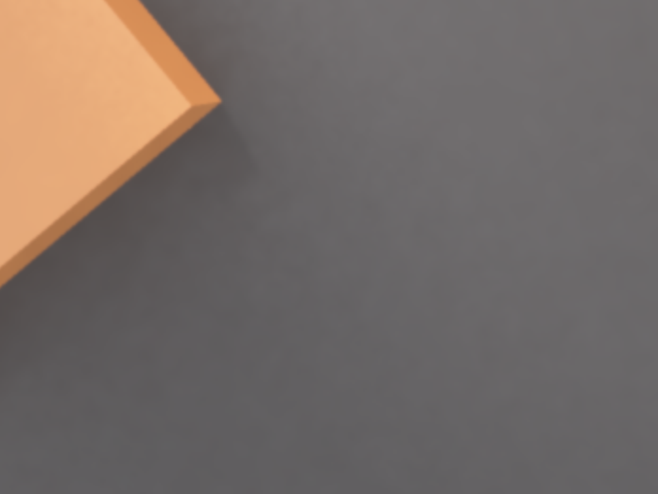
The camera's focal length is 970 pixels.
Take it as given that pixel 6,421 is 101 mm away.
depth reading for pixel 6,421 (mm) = 101
